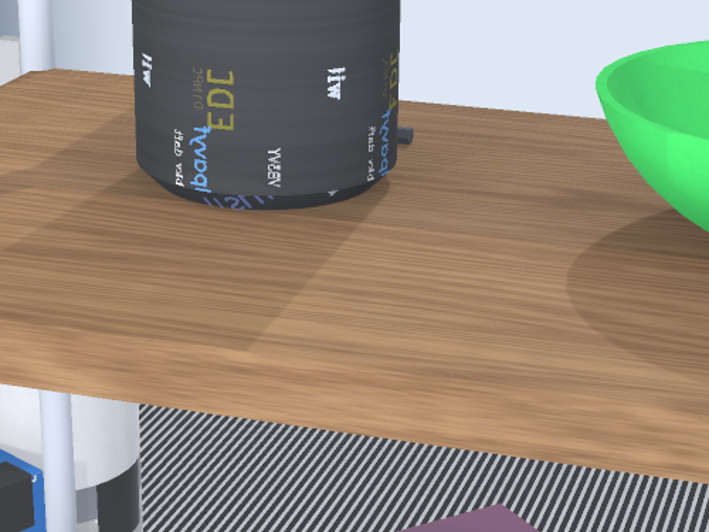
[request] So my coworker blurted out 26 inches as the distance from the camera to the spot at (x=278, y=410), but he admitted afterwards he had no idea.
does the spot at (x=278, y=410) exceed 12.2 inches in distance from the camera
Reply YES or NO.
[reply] YES
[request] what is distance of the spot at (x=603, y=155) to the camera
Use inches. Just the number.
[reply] 21.5
